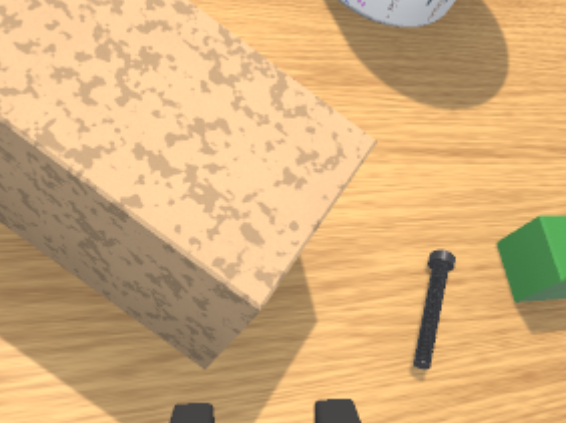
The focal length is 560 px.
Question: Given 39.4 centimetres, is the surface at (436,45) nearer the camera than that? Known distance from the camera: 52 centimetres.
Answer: no

